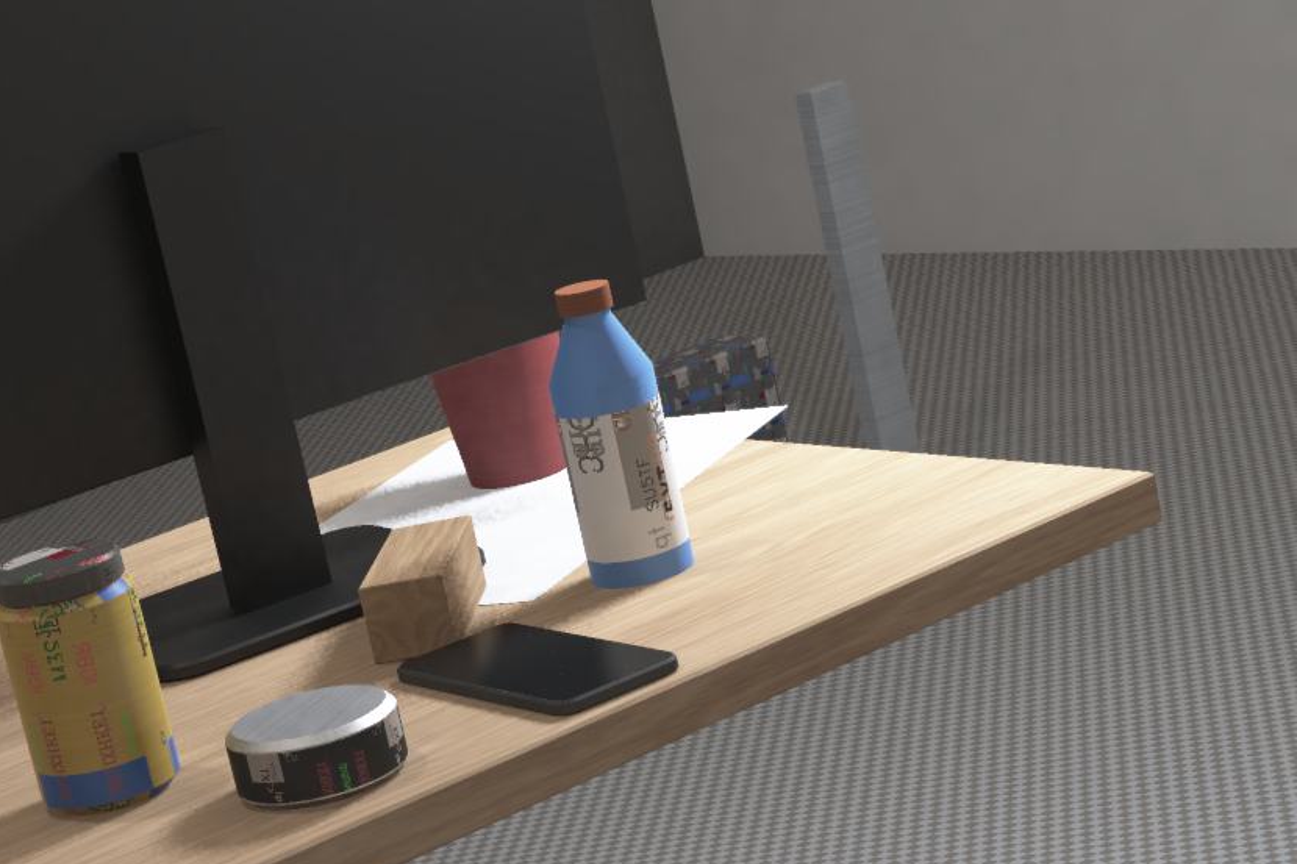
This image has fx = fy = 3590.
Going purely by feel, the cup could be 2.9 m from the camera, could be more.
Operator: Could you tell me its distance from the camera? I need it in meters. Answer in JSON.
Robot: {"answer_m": 2.24}
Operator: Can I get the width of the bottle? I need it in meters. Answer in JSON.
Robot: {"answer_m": 0.06}
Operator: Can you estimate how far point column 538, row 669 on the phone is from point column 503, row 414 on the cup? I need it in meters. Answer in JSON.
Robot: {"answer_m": 0.44}
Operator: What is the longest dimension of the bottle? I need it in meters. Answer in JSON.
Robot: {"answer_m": 0.17}
